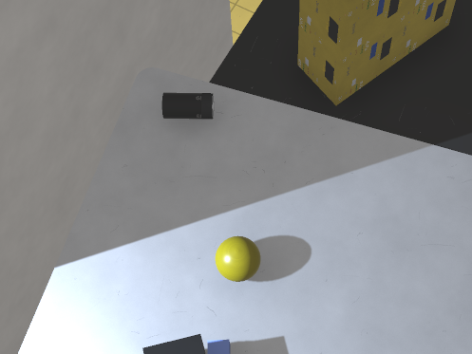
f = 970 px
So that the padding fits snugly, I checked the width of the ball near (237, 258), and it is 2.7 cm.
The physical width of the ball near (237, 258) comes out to 2.7 cm.
